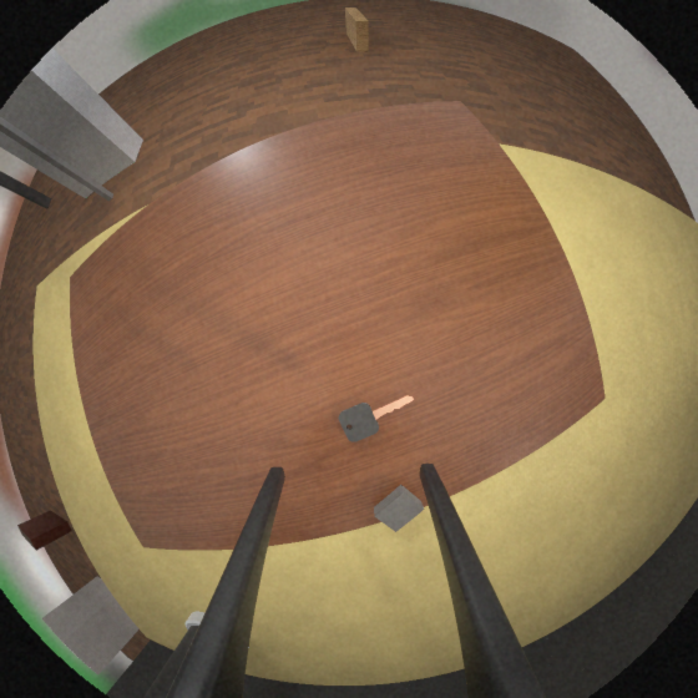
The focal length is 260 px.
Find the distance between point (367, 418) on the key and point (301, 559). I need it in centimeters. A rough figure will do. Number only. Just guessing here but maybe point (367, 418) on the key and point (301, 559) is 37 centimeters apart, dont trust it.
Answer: 15
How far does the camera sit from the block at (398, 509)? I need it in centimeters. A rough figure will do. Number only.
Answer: 16
